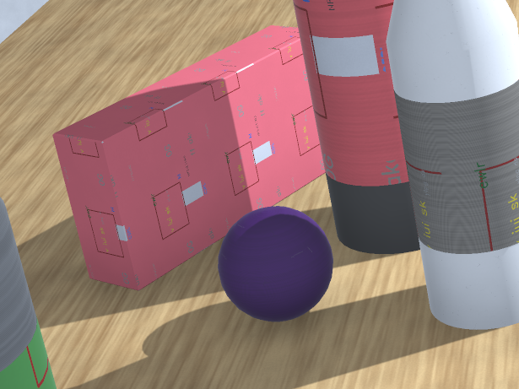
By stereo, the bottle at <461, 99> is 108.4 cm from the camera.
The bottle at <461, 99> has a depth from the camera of 108.4 cm.
